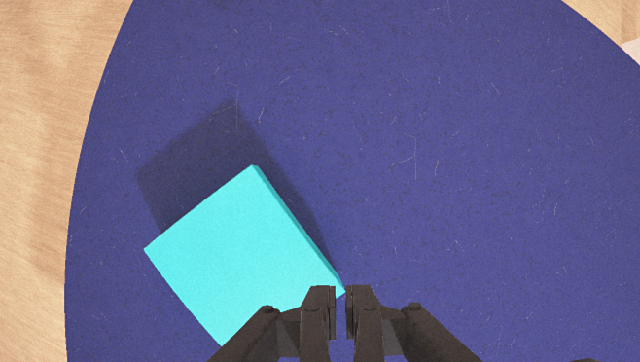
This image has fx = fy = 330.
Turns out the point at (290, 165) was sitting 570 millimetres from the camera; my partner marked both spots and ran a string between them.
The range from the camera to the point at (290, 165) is 570 millimetres.
